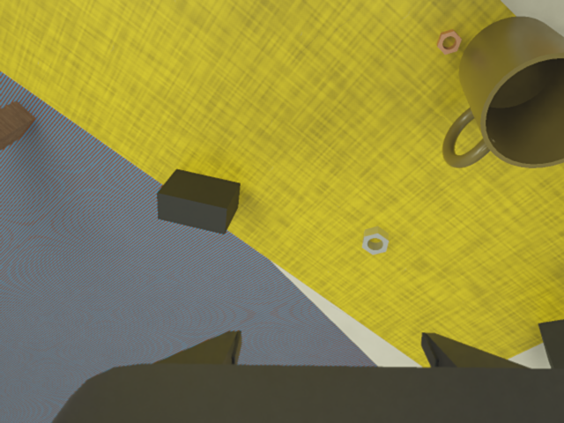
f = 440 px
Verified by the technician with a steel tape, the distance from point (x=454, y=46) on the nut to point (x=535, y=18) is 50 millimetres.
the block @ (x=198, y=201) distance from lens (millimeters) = 360
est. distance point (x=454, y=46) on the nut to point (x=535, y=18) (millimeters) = 50
